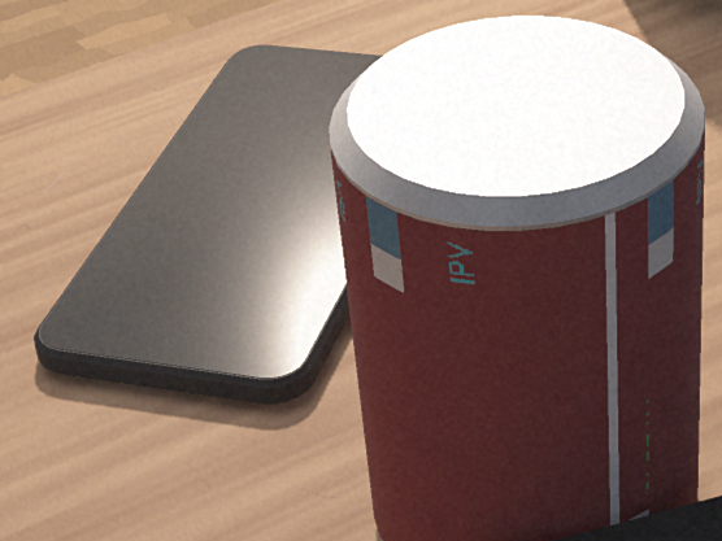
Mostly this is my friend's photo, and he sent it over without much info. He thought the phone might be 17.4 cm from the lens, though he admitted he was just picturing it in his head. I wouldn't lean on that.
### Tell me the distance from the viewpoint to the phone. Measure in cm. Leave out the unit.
53.5

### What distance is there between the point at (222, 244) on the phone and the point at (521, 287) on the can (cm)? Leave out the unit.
17.8

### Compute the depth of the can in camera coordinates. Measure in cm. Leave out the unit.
37.2

